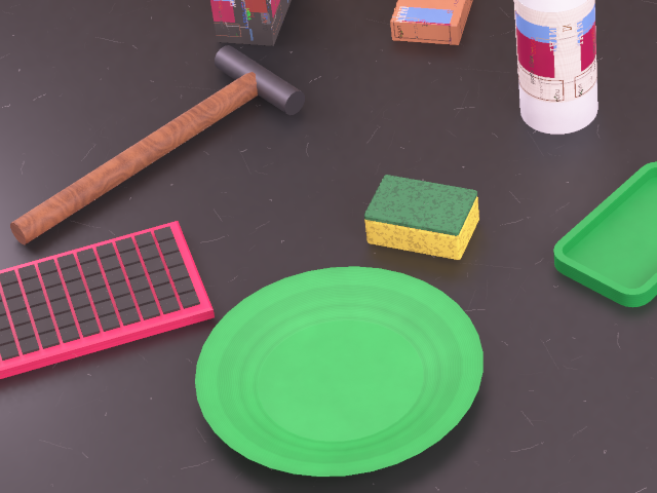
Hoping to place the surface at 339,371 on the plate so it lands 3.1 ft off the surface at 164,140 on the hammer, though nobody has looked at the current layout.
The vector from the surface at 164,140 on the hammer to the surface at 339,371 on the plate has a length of 1.2 ft.
